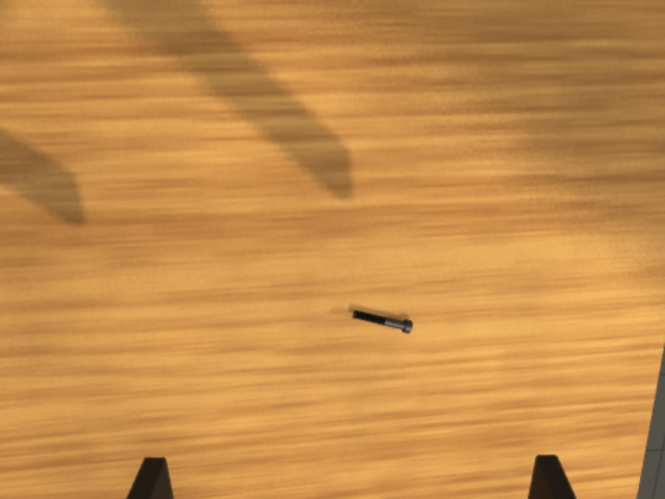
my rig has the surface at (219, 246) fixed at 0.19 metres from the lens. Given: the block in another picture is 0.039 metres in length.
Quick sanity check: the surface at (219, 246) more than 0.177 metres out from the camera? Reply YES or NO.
YES

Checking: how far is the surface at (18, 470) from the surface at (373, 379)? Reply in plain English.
I get 0.138 metres.

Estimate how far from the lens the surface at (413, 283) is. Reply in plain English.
0.201 metres from the camera.

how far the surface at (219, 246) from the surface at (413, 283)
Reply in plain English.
It comes to 0.072 metres.

